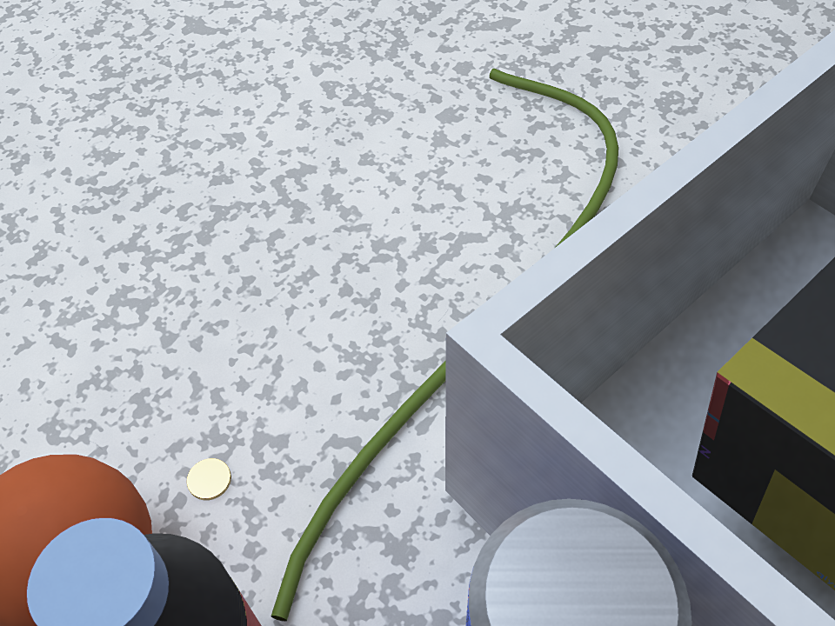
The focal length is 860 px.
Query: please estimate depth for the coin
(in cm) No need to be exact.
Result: Roughly 36 cm
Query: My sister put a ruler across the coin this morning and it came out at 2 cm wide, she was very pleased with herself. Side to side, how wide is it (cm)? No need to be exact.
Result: 2 cm
